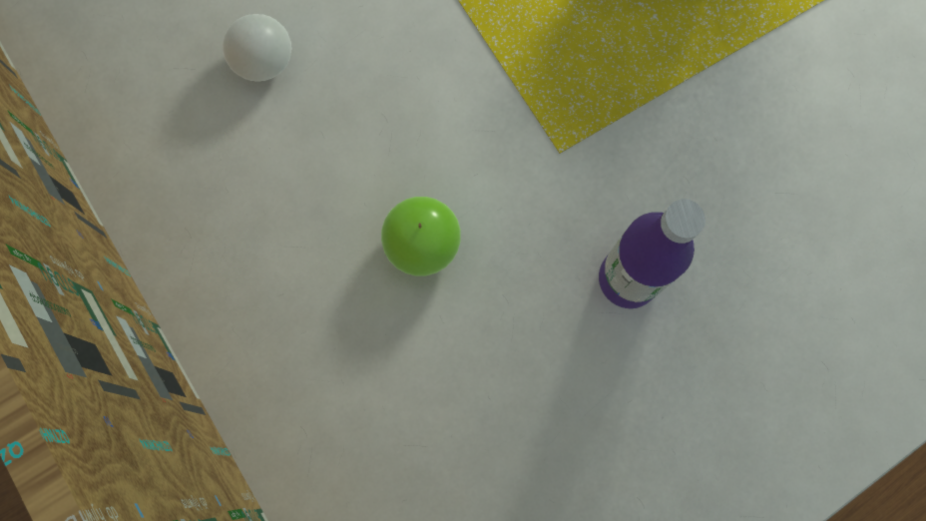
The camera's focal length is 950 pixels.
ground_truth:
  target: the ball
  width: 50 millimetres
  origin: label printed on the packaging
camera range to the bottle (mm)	595
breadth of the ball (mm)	50
